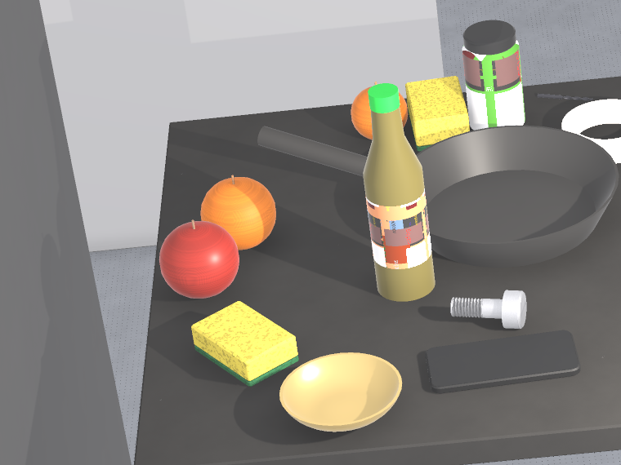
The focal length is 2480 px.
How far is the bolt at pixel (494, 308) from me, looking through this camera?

Somewhere near 2.46 m.

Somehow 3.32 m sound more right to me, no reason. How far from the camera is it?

It's roughly 2.46 m from the lens.

